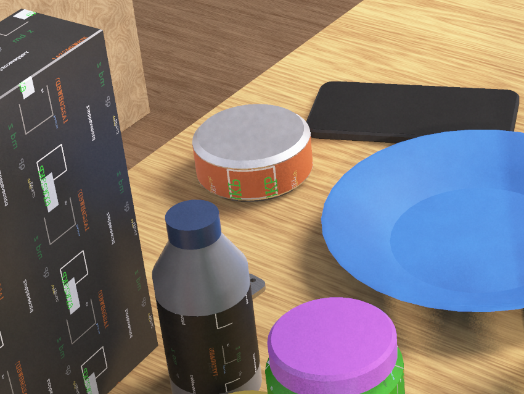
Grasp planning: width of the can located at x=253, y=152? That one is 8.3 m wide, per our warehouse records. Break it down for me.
8.3 m can't be right, so I'll go by the picture.
Depth ~ 103.9 cm
Edge pixels: (194, 158), (310, 147)
Size in the image = sqrt((310 - 194)**2 + (158 - 147)**2) = 117 px
Focal length ~ 1460 px
Actual size = depth * size in the image / focal length = 103.9 * 117 / 1460 = 8.3 cm
